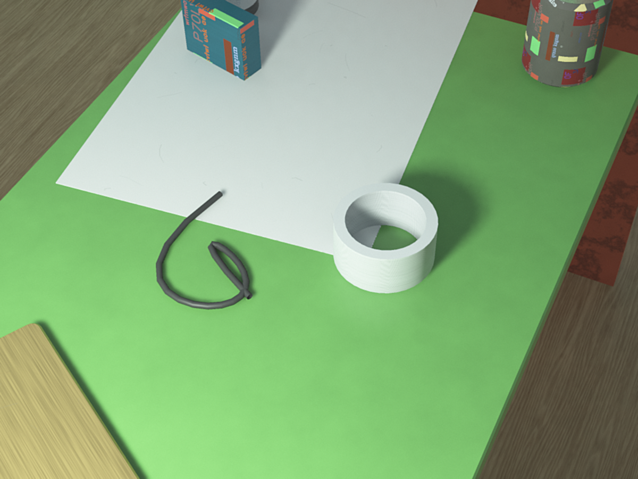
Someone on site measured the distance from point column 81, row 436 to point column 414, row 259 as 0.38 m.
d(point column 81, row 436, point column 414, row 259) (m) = 0.38
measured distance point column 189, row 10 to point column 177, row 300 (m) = 0.43
